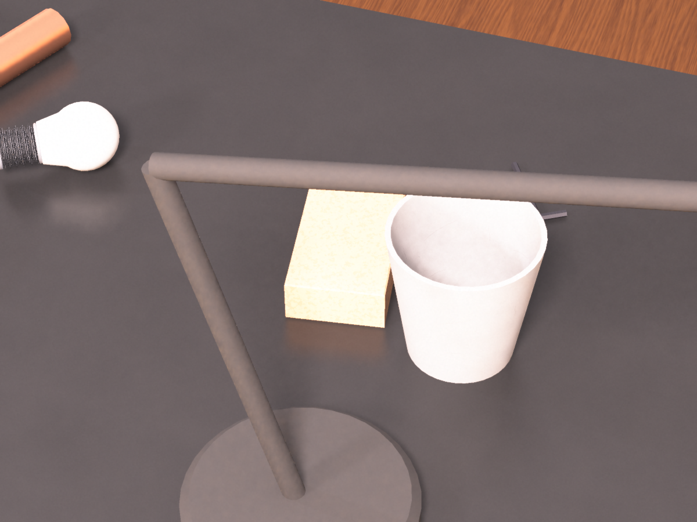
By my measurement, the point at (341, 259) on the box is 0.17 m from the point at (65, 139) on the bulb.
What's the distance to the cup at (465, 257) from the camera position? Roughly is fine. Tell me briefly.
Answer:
The camera is 0.88 m from the cup at (465, 257).
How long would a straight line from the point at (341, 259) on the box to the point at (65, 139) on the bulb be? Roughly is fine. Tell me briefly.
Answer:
I get 0.17 m.
